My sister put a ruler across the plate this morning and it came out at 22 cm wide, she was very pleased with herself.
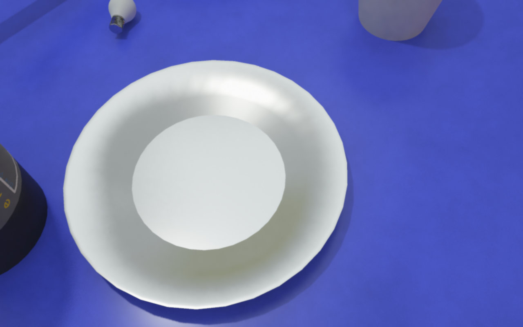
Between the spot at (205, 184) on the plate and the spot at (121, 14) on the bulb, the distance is 21 cm.
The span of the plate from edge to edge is 22 cm.
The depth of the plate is 37.2 cm.
